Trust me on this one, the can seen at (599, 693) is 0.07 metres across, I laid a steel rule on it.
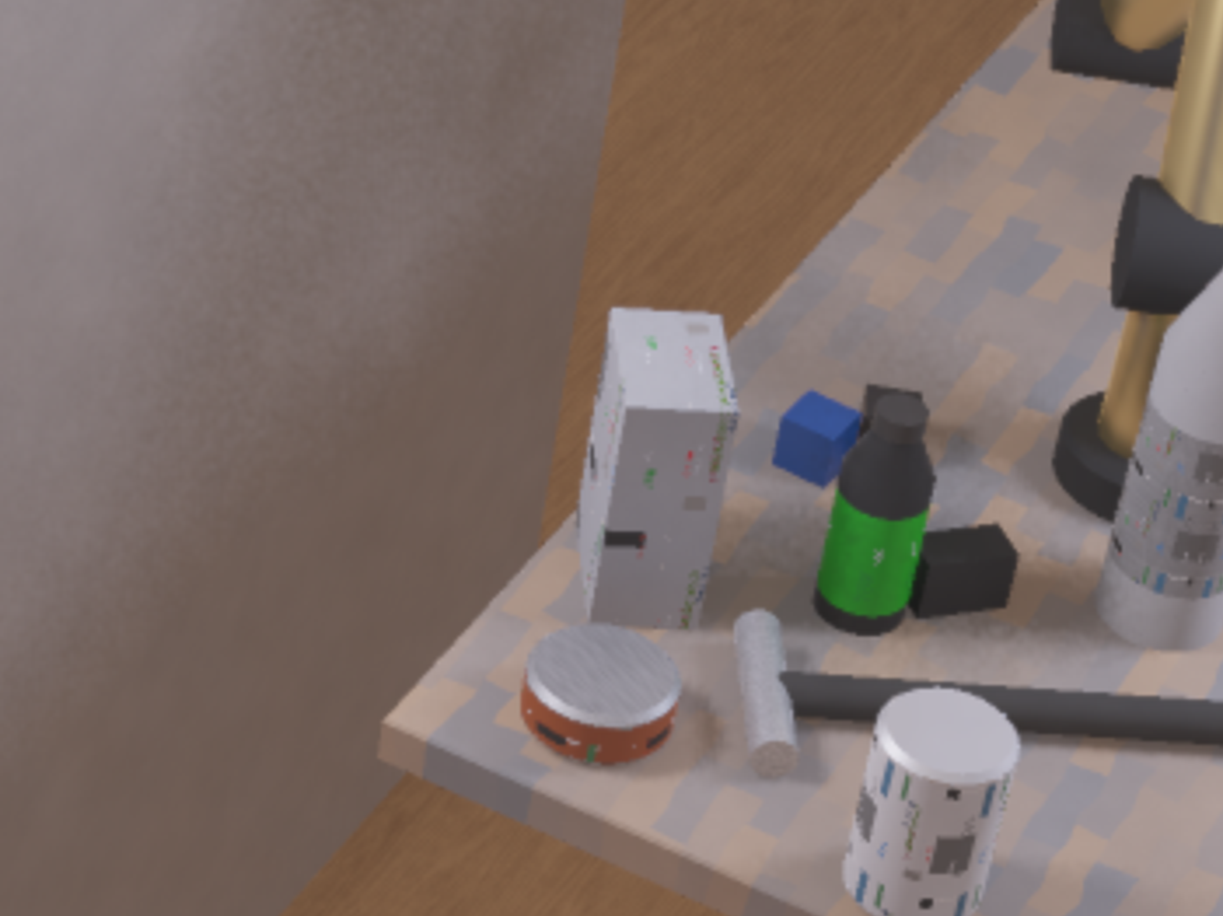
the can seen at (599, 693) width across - 0.07 metres
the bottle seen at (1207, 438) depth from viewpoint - 1.82 metres
